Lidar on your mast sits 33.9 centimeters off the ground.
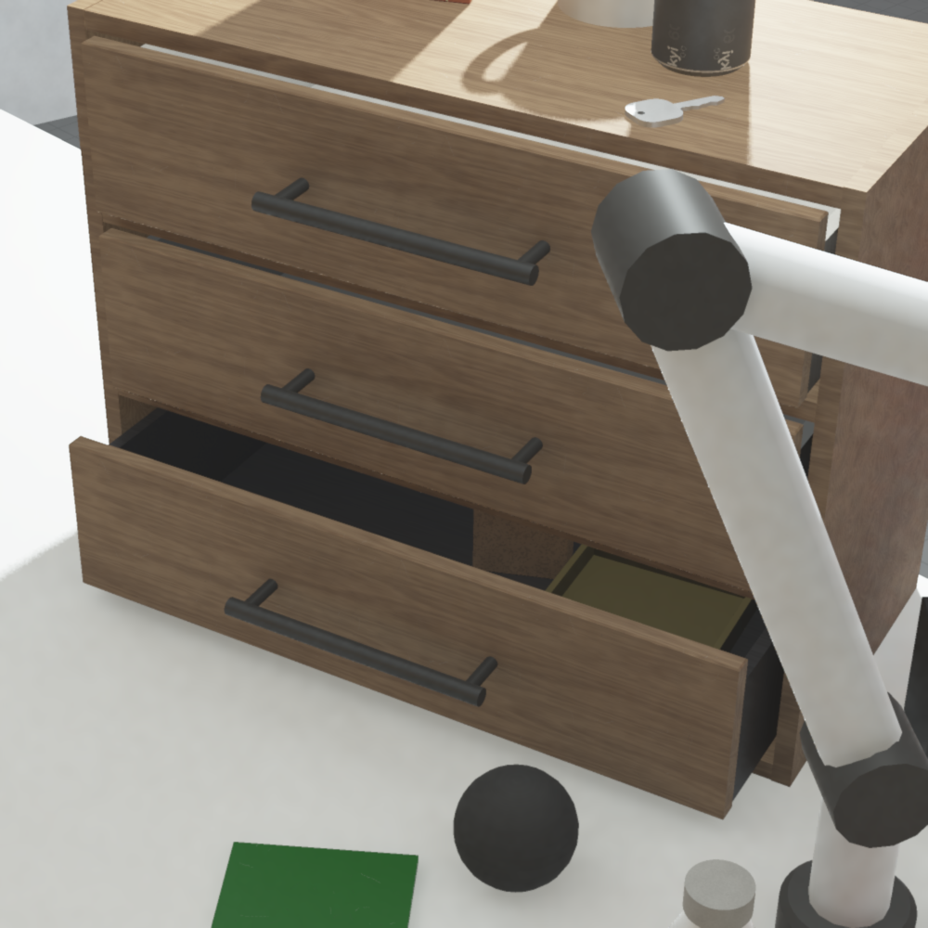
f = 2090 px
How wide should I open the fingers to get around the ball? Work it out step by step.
Depth ≈ 109.4 cm
Edge pixels: (453, 828), (578, 828)
Apparent span = 578 - 453 = 125 px
True span = depth * apparent span / focal length = 109.4 * 125 / 2090 = 6.5 cm
